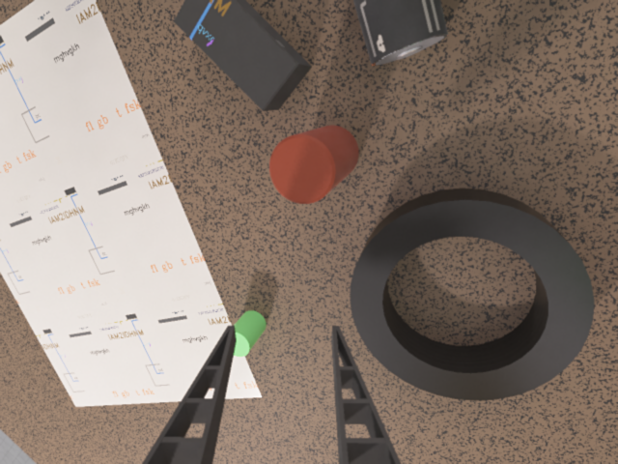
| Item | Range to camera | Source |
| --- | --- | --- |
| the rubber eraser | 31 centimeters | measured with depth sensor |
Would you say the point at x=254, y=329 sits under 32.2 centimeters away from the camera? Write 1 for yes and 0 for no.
1

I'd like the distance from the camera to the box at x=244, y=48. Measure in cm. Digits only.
17.7

